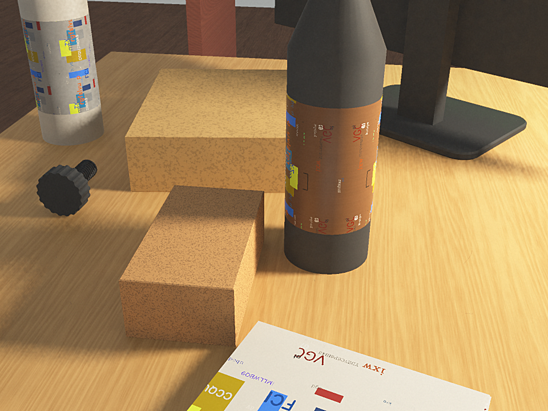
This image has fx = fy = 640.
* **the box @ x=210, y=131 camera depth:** 65.9cm
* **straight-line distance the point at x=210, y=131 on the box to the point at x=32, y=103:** 260.2cm
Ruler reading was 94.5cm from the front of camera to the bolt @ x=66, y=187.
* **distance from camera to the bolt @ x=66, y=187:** 94.5cm
